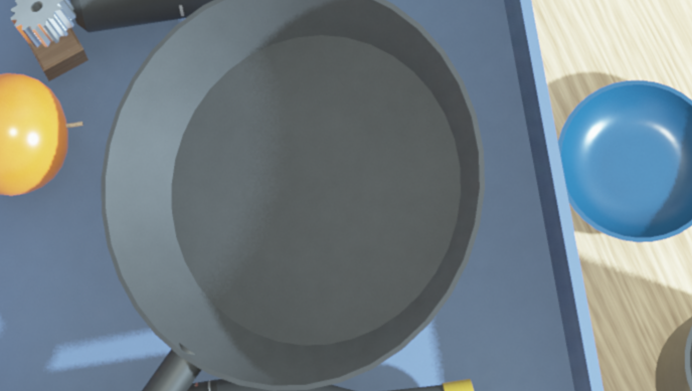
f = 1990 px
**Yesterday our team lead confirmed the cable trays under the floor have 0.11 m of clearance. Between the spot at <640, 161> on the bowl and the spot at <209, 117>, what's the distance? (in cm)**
27.8 cm

